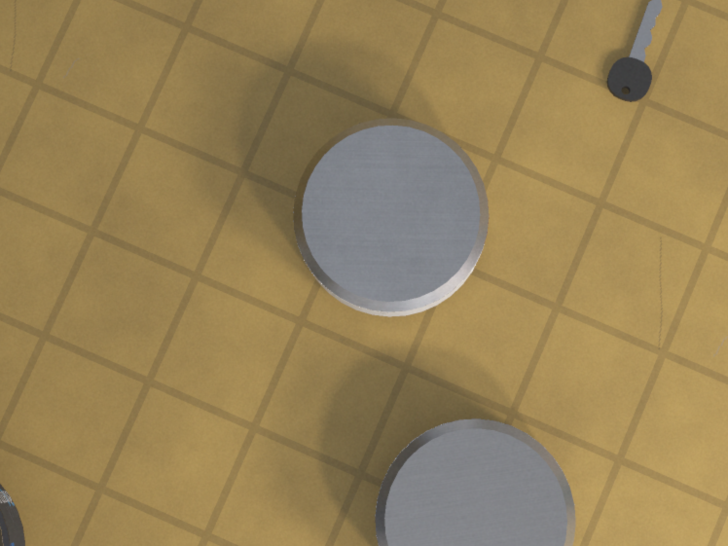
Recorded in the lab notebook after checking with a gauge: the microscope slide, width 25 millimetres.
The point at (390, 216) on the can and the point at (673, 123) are 142 millimetres apart.
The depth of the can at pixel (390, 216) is 662 millimetres.
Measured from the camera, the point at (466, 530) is 647 millimetres away.
